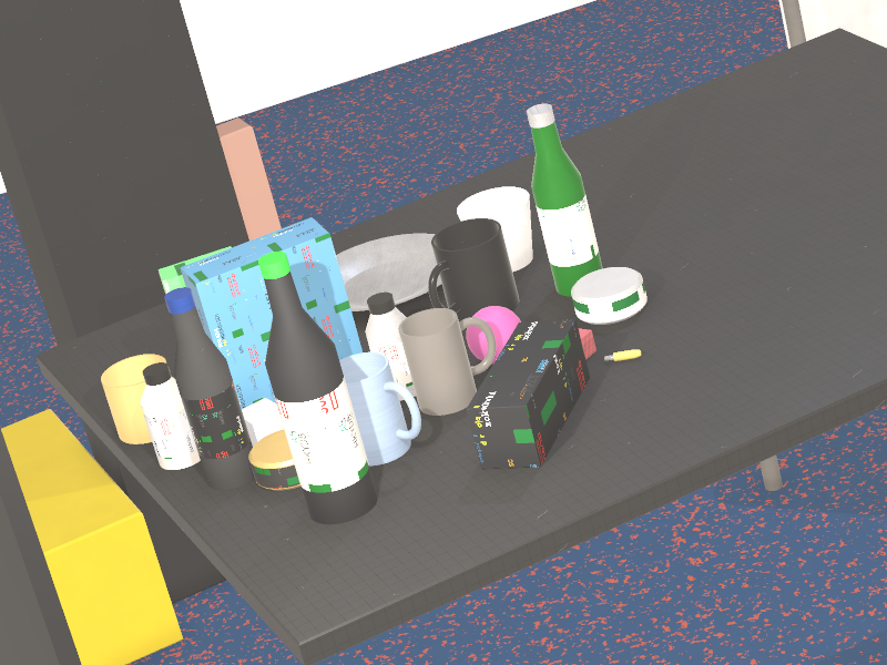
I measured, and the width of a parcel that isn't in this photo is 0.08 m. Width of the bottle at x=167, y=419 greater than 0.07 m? No.
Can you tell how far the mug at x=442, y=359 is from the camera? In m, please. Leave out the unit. 3.27
